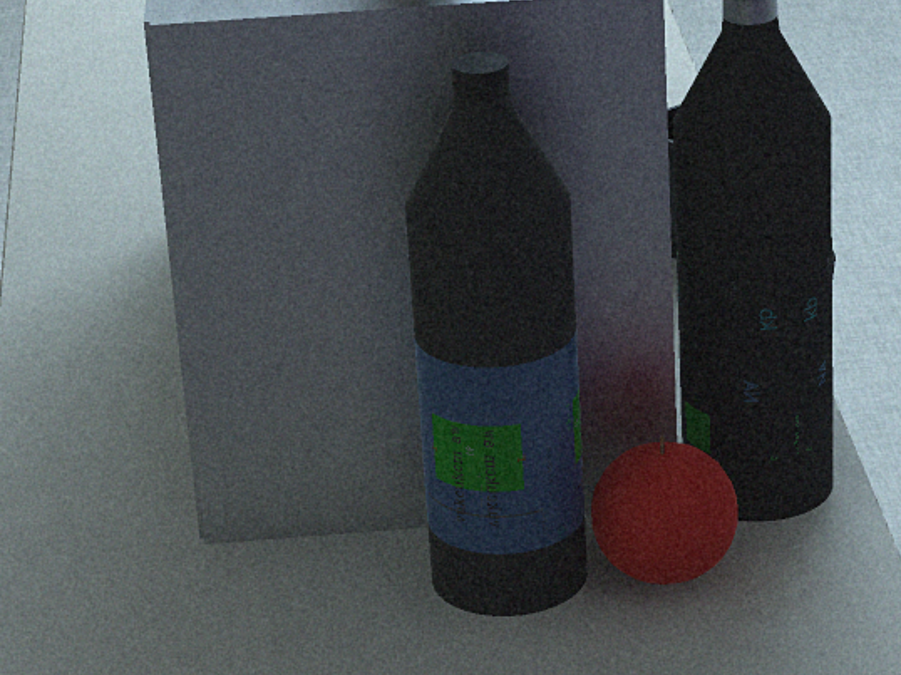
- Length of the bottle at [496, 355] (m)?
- 0.32 meters
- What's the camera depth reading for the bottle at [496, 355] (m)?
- 1.69 meters
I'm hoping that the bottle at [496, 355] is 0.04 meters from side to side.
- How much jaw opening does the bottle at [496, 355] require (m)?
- 0.09 meters
